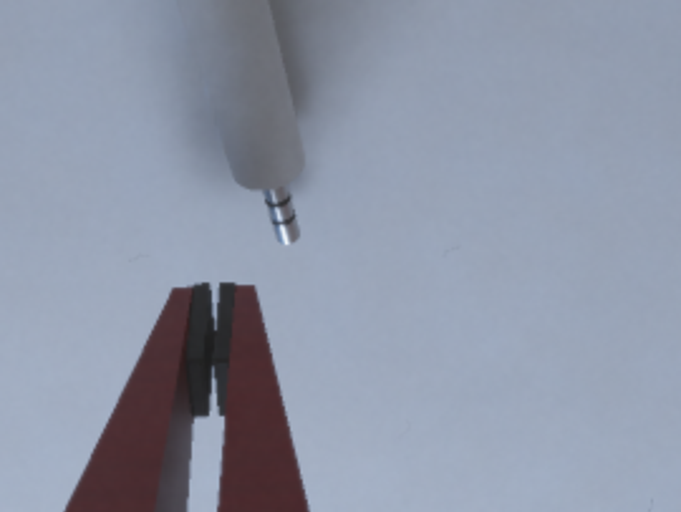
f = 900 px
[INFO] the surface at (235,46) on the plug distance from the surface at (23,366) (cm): 8
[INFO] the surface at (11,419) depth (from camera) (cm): 16
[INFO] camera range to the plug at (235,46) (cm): 10
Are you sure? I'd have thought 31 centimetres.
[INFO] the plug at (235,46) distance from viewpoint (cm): 10
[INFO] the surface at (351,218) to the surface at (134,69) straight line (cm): 4
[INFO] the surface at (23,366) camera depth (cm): 15
